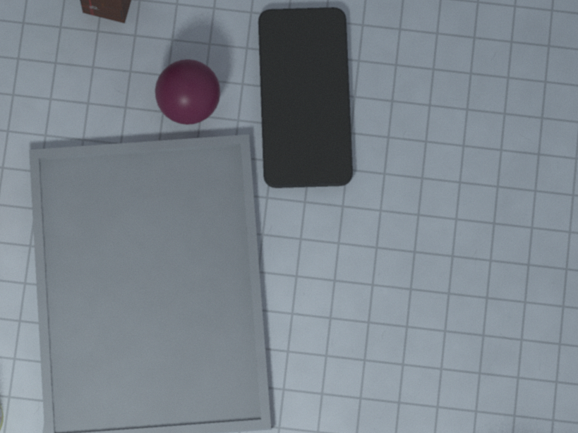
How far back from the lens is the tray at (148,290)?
7 feet.
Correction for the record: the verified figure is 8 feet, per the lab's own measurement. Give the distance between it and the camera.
8 feet.
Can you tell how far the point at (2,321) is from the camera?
8 feet.
